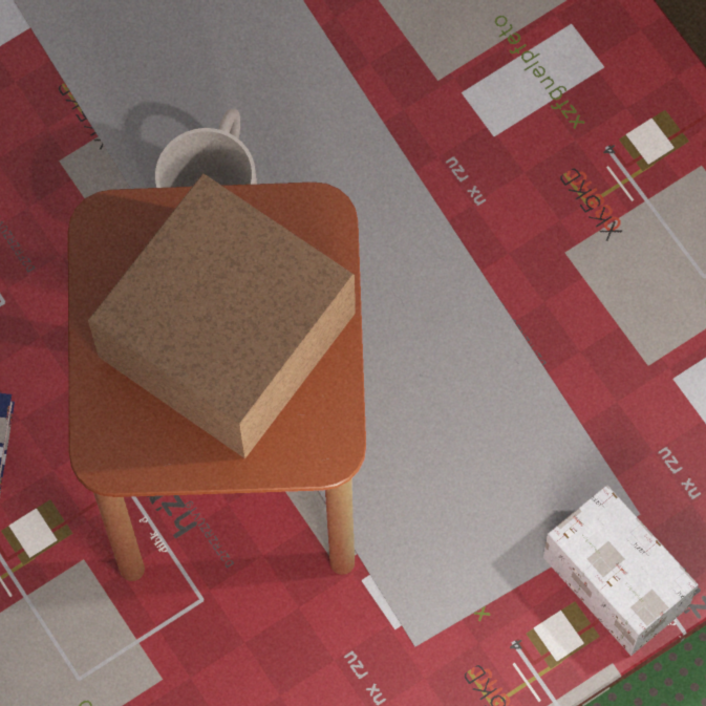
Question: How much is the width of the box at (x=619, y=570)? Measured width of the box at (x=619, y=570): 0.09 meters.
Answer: 0.09 meters.

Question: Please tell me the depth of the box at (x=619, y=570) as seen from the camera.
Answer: About 1.89 meters.

